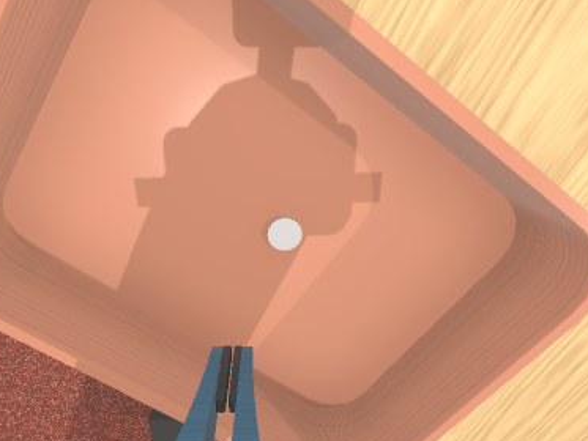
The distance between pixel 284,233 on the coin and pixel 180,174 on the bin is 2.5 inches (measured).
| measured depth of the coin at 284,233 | 8.4 inches. |
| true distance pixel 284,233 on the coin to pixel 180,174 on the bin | 2.5 inches. |
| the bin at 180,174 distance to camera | 7.8 inches. |
